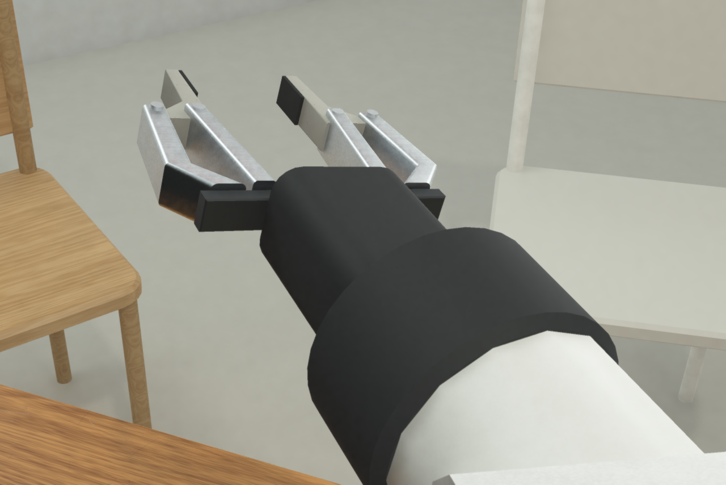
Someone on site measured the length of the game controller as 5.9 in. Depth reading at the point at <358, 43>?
132.2 in.
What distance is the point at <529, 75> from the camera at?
65.1 in.
